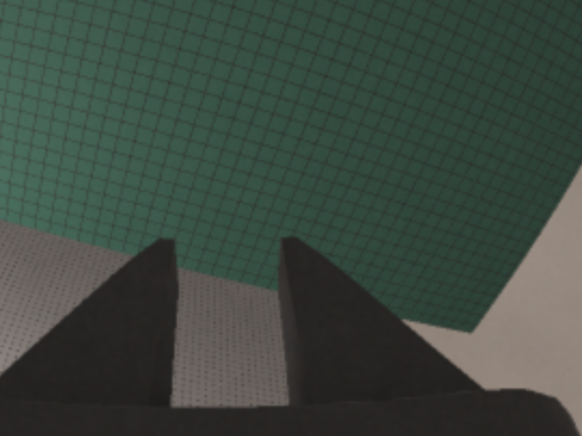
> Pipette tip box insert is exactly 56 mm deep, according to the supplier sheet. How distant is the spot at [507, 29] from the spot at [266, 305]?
550 mm
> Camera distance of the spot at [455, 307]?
592 mm
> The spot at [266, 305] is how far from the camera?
834 mm
